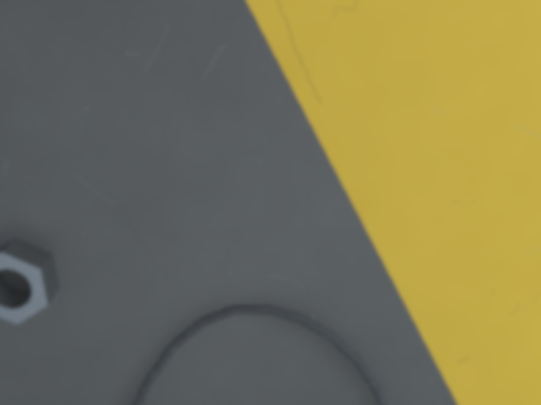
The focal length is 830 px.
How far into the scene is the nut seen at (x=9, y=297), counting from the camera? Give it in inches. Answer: 12.8 inches
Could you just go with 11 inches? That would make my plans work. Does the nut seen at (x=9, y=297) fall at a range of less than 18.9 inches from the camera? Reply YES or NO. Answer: YES
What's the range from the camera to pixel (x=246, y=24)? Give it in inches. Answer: 11.2 inches
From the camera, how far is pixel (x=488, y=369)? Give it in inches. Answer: 12.8 inches
